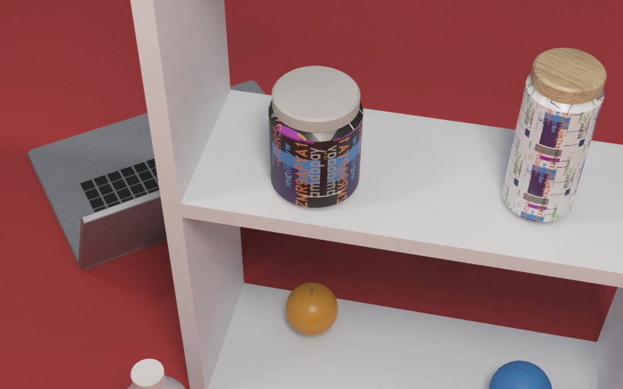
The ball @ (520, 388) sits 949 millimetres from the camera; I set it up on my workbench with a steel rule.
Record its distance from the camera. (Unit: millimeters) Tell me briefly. The z-distance from the camera to the ball @ (520, 388) is 949 millimetres.
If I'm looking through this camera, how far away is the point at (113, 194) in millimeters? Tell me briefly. Seen from the camera, the point at (113, 194) lies at a depth of 1239 millimetres.
